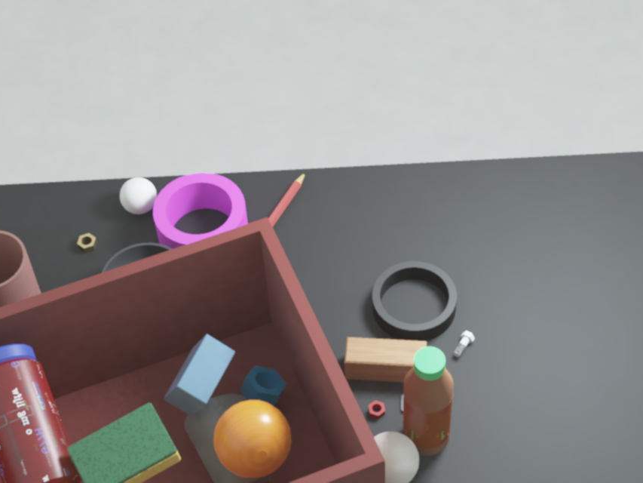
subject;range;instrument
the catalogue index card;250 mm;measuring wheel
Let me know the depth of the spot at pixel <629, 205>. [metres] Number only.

1.6

